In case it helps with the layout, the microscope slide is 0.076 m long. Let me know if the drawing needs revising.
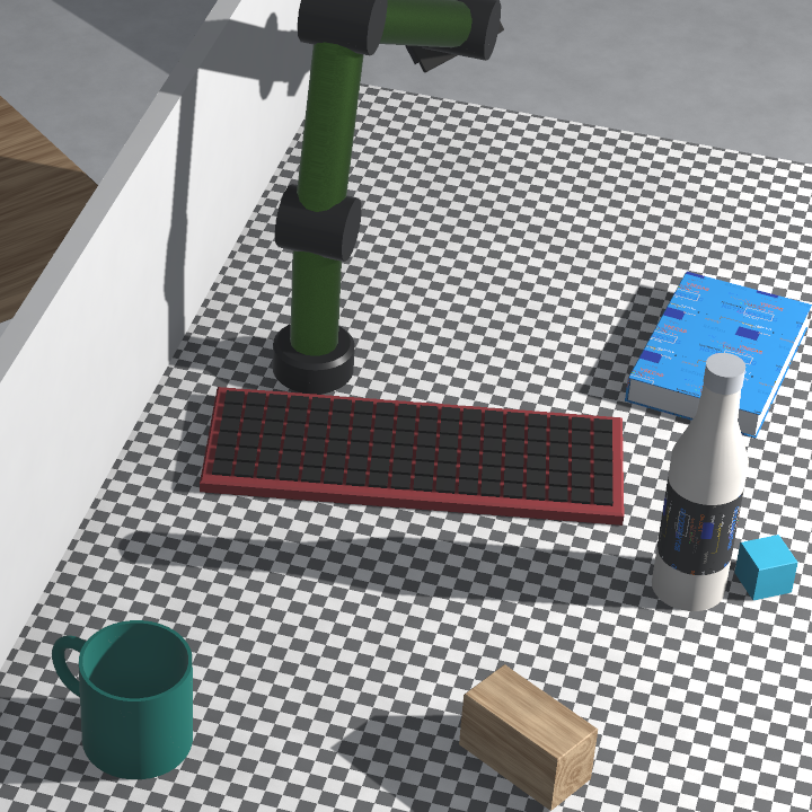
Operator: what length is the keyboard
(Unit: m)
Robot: 0.36 m.
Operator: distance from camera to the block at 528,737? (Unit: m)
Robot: 1.84 m.
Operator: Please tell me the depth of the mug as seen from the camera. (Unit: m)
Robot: 1.92 m.
